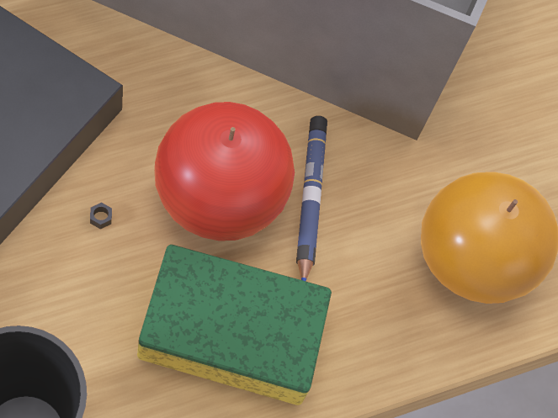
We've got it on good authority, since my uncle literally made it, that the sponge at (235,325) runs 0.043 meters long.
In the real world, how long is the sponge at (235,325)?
0.043 meters

